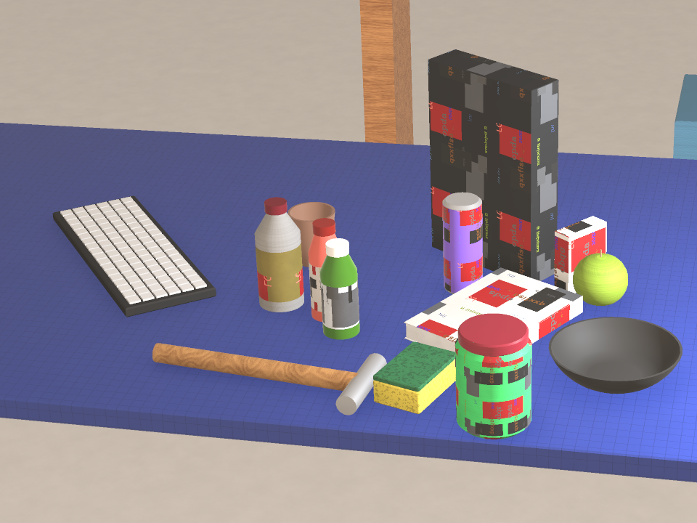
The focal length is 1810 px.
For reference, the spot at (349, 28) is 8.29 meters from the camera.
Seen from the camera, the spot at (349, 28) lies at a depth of 8.29 meters.
